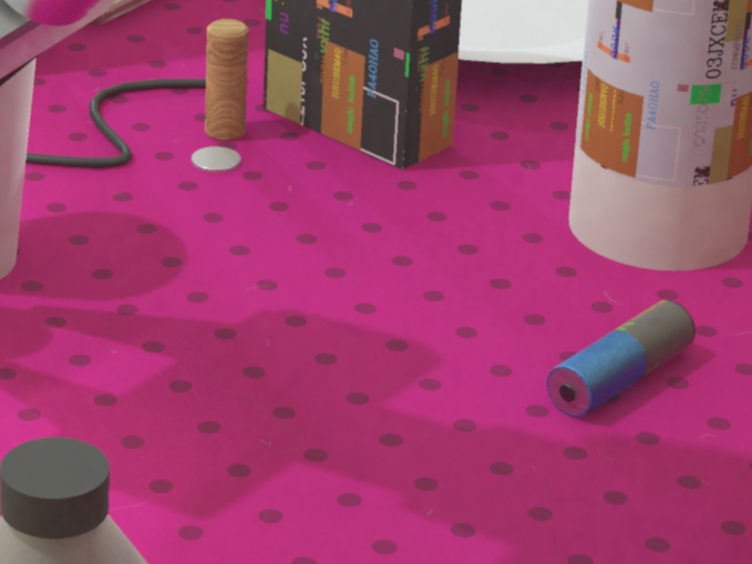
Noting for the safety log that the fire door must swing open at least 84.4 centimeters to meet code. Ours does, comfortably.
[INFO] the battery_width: 2 centimeters.
